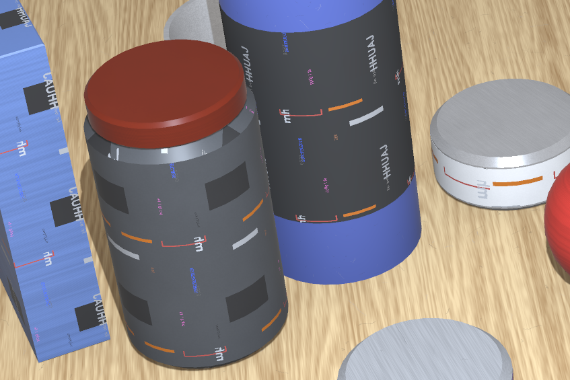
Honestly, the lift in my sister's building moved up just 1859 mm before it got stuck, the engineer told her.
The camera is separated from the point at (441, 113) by 1220 mm.
